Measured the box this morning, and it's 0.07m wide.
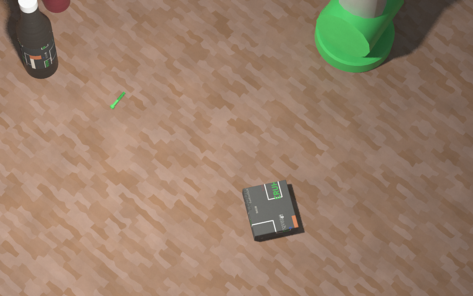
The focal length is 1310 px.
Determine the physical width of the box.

0.07m

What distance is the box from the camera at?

1.98m

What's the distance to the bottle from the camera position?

1.95m

